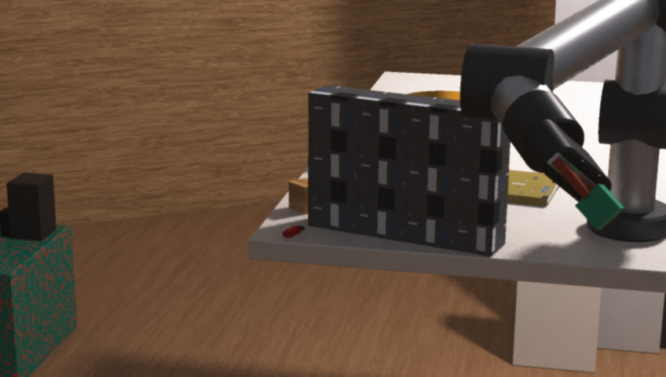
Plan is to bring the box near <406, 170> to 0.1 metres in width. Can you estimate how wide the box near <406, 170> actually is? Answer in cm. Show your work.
Distance ≈ 176.5 cm
Edges: (308, 159), (508, 182)
Apparent size = sqrt((508 - 308)^2 + (182 - 159)^2) = 201 px
Focal length ≈ 1270 px
Real size = distance * apparent size / focal length = 176.5 * 201 / 1270 = 27.9 cm
